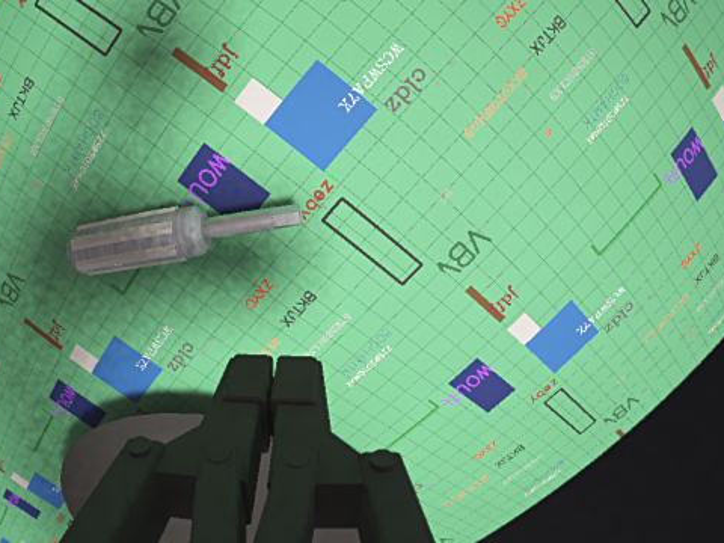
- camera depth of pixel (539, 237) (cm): 18
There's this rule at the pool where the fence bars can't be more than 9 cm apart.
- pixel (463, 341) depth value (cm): 20
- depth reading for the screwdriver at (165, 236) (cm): 15
